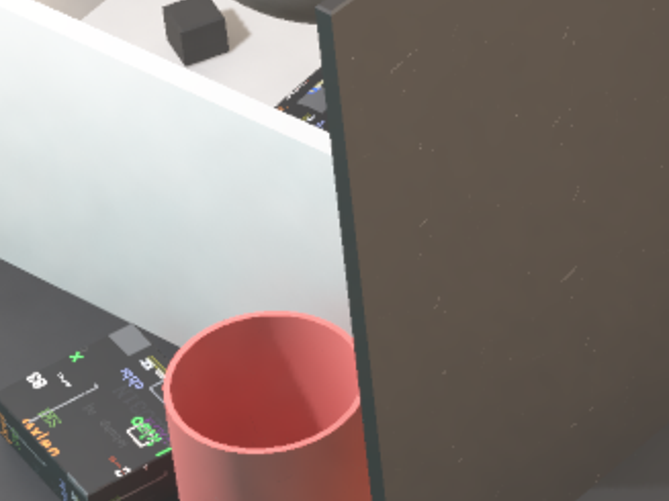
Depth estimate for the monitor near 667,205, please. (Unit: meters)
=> 1.69m or so.
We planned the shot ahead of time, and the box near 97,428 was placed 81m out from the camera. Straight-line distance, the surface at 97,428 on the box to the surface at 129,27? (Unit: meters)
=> Looks like 0.32m.
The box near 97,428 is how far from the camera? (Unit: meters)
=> I think there's been a mix-up: it looks like 1.91m, not 81m.
